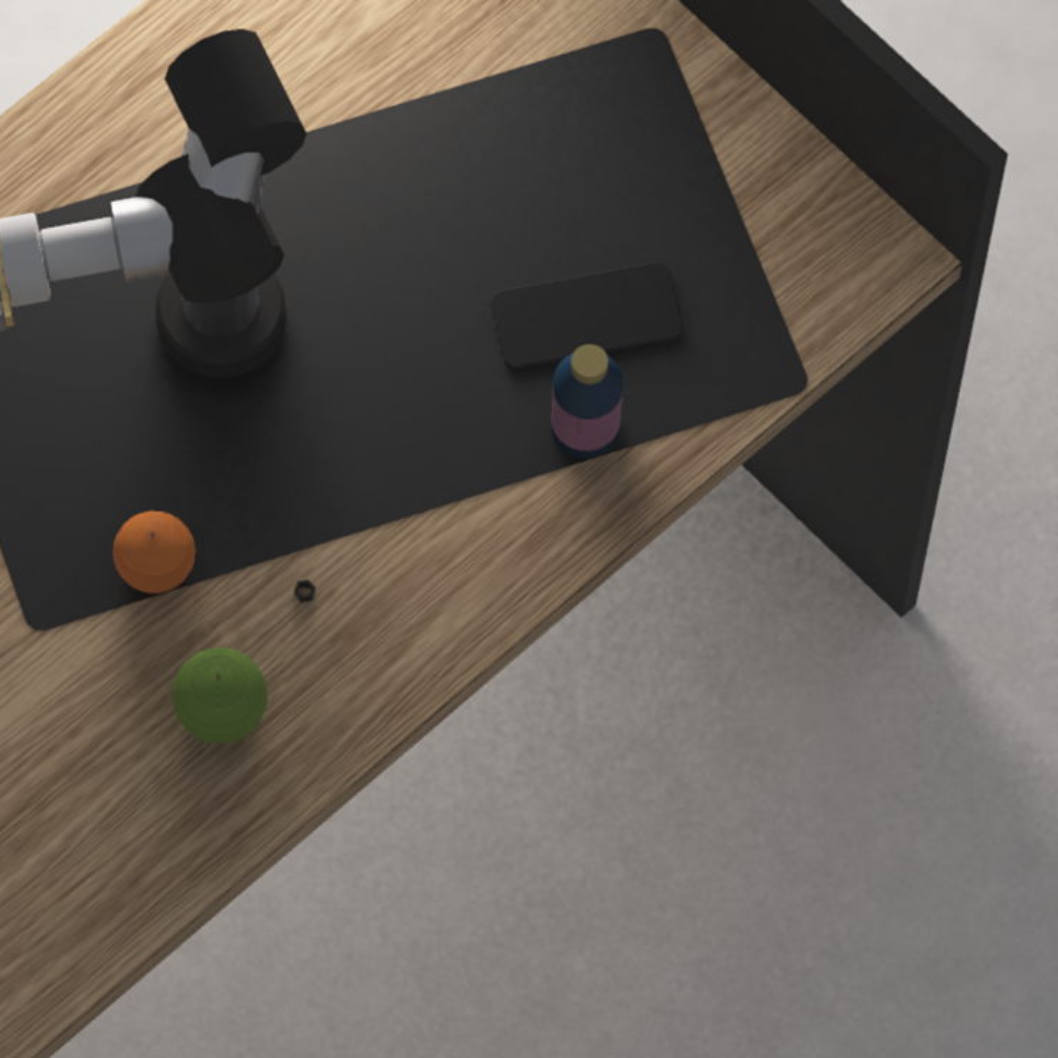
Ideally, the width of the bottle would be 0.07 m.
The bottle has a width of 0.06 m.
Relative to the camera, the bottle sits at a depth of 4.82 m.
